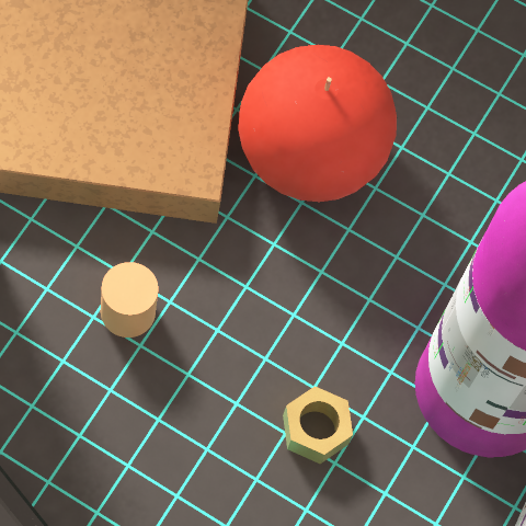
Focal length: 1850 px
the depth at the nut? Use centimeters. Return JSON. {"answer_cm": 96.1}
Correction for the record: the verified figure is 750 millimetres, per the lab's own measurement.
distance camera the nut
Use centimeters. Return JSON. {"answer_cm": 75}
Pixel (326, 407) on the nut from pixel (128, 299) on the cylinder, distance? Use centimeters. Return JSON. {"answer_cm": 9.1}
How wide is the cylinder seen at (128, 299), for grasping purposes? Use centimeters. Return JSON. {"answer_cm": 2.2}
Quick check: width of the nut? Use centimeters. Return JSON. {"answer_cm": 2.8}
